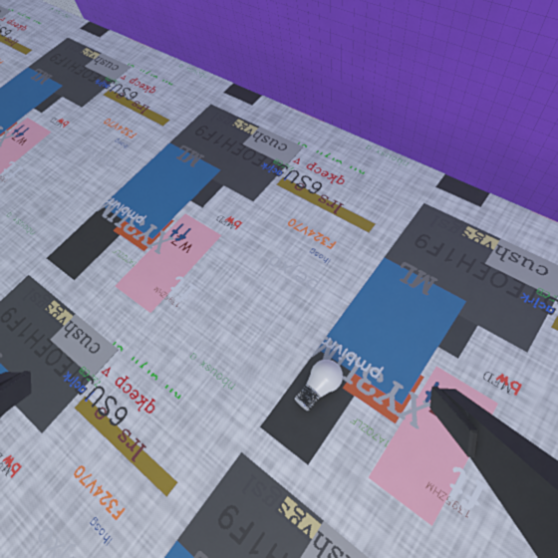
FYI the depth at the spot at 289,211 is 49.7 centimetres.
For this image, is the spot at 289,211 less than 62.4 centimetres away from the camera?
yes
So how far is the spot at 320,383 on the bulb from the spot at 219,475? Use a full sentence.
From the spot at 320,383 on the bulb to the spot at 219,475 it is 11.6 centimetres.
